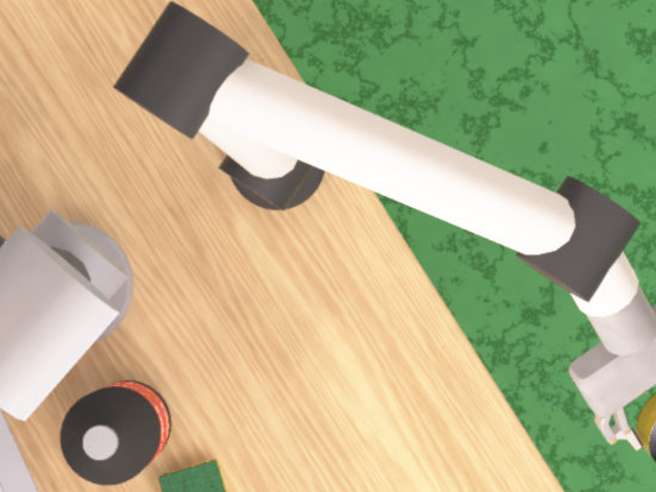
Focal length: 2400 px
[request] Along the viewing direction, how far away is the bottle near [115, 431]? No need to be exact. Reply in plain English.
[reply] About 215 cm.
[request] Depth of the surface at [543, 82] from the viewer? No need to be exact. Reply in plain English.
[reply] Somewhere near 338 cm.
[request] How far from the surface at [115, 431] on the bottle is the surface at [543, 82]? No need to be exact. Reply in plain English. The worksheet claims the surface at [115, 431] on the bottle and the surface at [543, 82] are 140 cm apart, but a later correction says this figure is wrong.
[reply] Roughly 138 cm in a straight line.
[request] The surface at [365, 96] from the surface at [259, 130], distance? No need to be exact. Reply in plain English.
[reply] My estimate is 147 cm.
